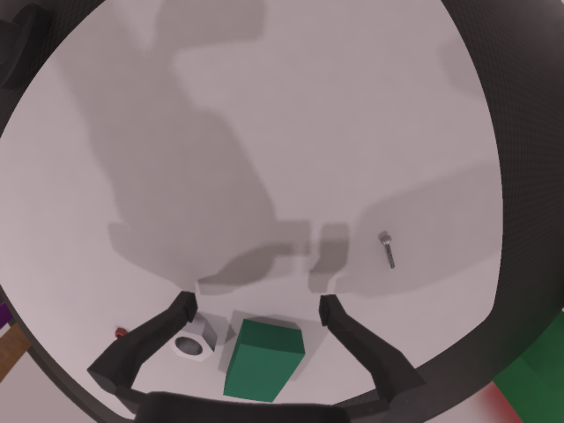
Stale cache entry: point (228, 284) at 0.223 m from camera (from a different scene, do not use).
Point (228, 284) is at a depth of 0.133 m.
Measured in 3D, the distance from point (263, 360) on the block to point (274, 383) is 0.033 m.
